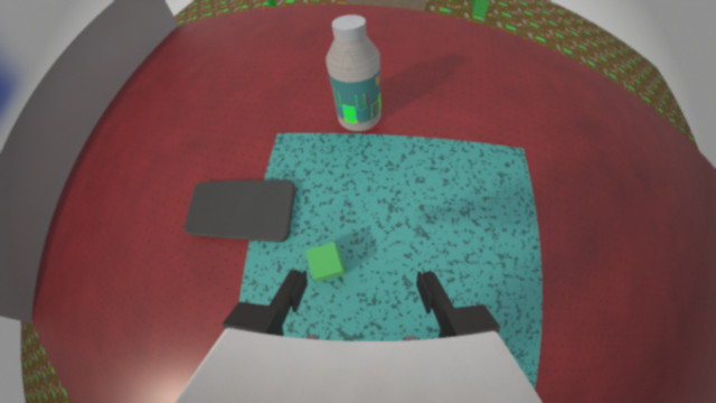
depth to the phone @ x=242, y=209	26 centimetres
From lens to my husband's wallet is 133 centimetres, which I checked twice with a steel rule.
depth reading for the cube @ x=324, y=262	21 centimetres
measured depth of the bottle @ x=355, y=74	22 centimetres
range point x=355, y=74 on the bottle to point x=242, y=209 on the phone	18 centimetres
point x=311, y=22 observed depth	42 centimetres
